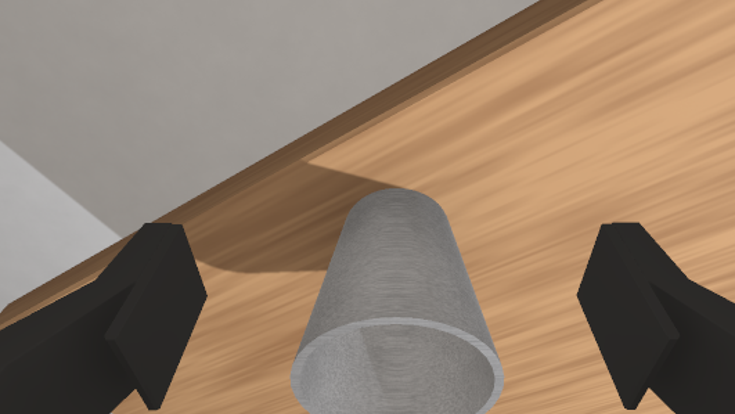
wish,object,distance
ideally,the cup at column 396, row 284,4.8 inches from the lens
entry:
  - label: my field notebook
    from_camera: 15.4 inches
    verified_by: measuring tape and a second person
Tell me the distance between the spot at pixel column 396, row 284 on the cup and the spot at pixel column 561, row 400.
8.6 inches.
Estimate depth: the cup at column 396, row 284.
5.6 inches.
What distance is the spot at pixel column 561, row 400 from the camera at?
11.6 inches.
